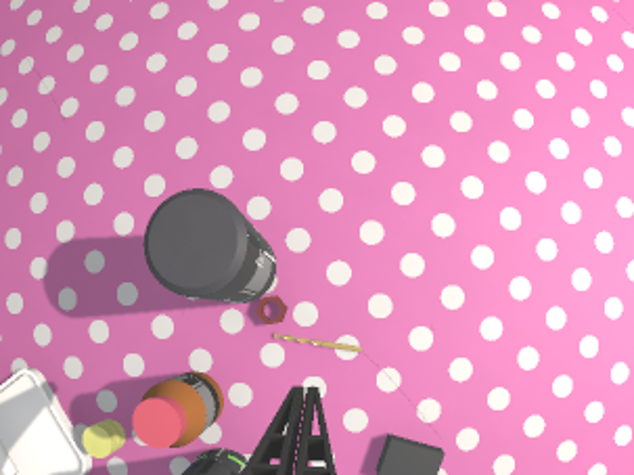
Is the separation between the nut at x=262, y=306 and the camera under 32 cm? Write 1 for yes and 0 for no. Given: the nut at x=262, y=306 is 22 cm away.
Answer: 1
